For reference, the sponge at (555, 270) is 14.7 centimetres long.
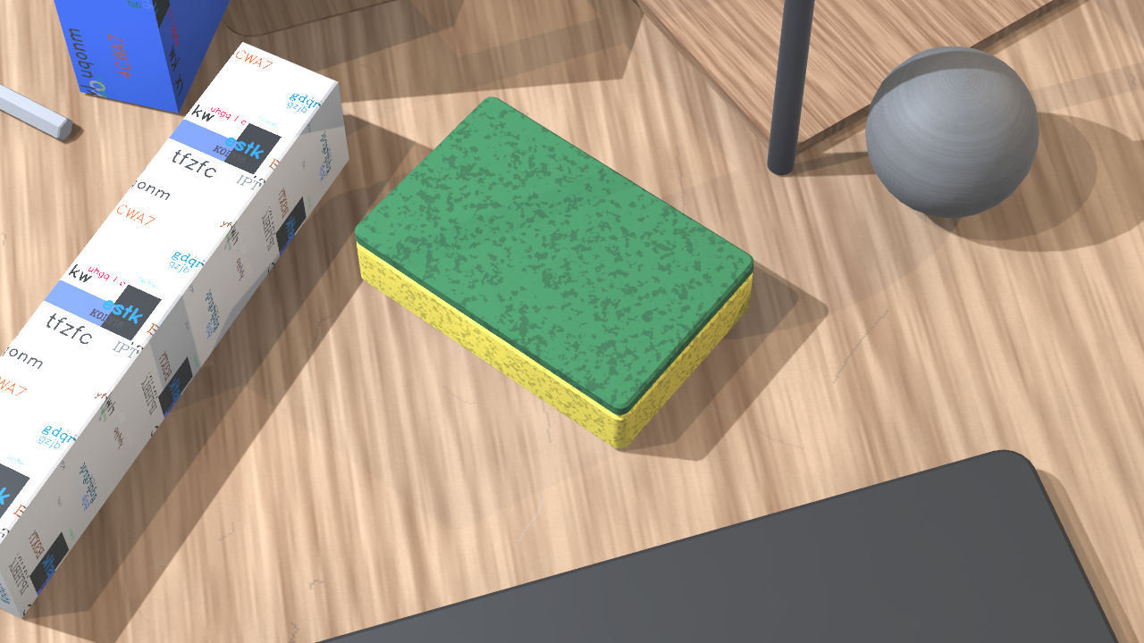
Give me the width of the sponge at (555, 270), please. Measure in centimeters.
9.9
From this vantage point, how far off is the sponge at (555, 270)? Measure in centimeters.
98
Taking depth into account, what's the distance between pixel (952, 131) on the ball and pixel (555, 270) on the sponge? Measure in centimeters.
17.4
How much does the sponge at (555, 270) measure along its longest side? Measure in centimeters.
14.7
